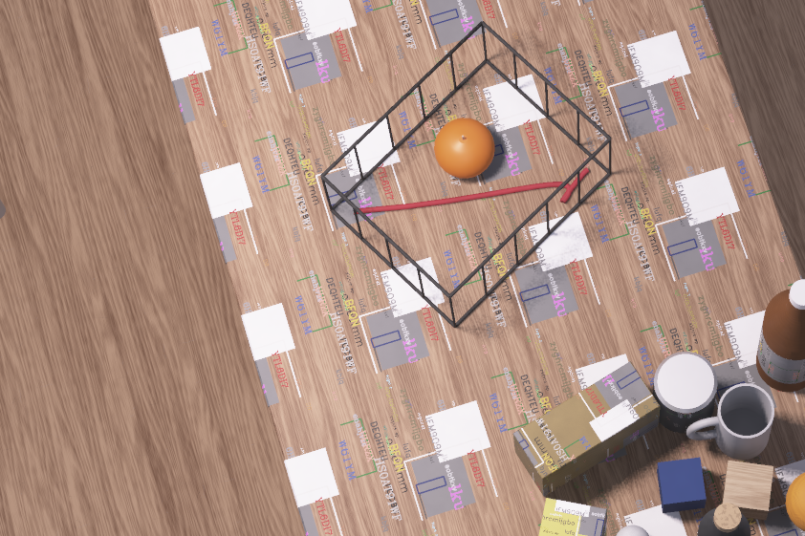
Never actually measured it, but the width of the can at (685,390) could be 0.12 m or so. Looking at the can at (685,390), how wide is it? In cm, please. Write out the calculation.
Distance from the camera ~ 345.8 cm
Edge pixels: (653, 389), (715, 395)
Size in pixels = sqrt((715 - 653)**2 + (395 - 389)**2) = 62 px
Focal length ~ 2980 px
Physical size = distance from the camera * size in pixels / focal length = 345.8 * 62 / 2980 = 7.2 cm
